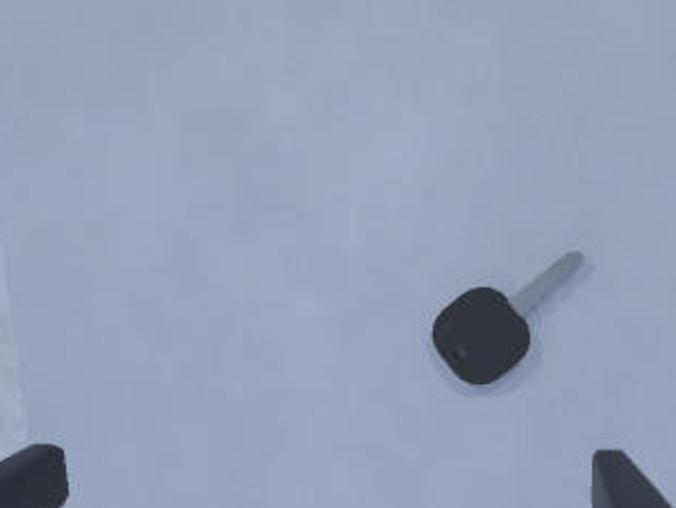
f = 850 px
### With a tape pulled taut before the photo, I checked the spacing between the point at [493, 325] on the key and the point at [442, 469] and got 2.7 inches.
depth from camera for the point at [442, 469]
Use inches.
14.2

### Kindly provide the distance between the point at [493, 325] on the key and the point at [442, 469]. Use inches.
2.7

